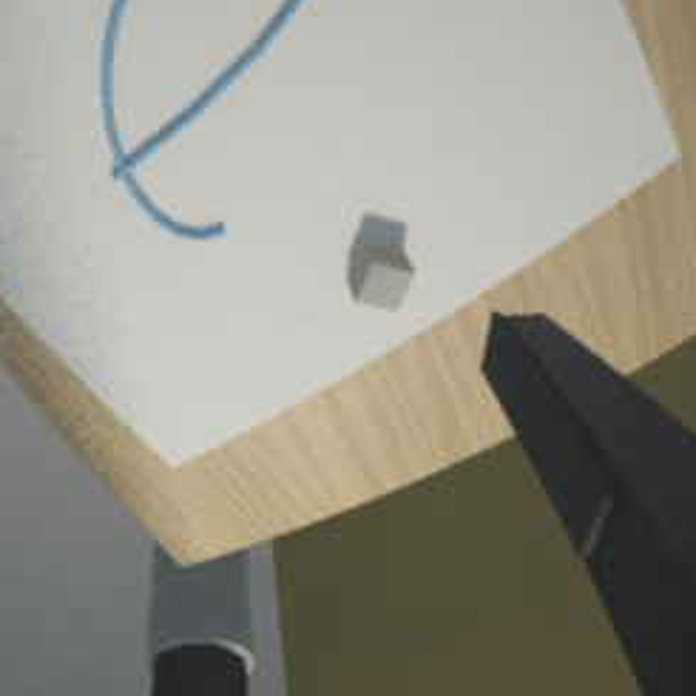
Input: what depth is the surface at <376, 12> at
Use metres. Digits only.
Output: 0.287
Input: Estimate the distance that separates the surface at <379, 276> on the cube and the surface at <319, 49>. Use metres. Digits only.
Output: 0.113
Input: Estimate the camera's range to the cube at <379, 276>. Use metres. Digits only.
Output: 0.339
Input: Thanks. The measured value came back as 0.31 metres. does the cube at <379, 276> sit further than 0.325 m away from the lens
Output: Nope
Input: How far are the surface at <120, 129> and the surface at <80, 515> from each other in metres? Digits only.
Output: 1.47
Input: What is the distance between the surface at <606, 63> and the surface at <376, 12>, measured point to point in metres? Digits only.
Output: 0.118
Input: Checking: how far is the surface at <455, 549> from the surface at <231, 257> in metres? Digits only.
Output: 0.387
